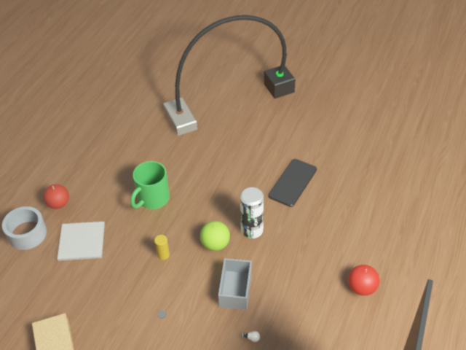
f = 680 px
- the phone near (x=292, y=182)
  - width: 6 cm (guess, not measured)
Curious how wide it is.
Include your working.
Distance from the camera ≈ 173.3 cm
Edges: (281, 175), (304, 189)
Apparent size = √((304 − 281)² + (189 − 175)²) = 27 px
True size = distance from the camera × apparent size ÷ focal length = 173.3 × 27 ÷ 680 = 6.9 cm
